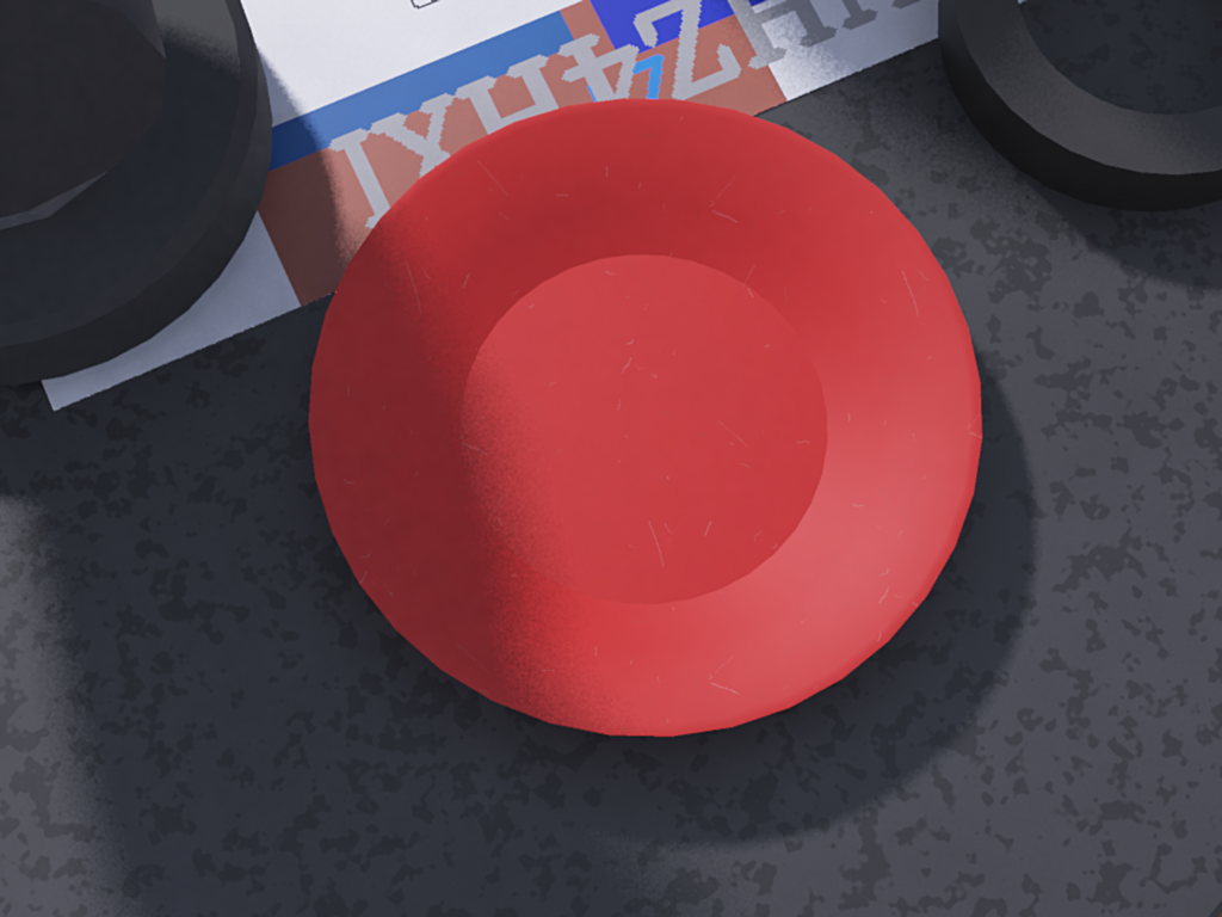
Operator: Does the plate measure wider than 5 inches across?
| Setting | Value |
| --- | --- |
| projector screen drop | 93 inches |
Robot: yes
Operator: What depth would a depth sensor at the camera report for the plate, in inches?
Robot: 22 inches
